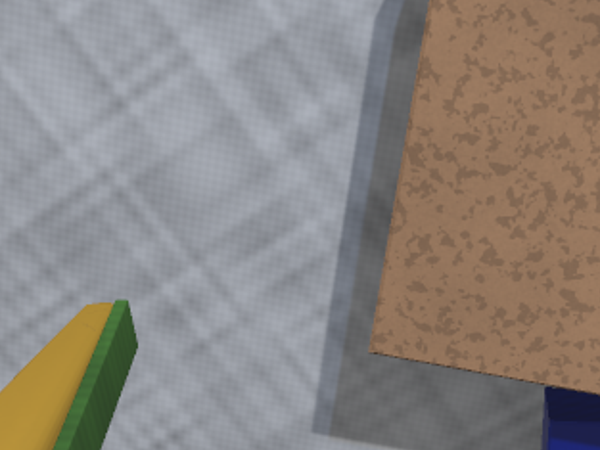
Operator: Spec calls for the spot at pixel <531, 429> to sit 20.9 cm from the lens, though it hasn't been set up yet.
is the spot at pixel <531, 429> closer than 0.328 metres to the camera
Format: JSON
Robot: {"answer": true}
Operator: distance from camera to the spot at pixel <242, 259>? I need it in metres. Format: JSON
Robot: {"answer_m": 0.23}
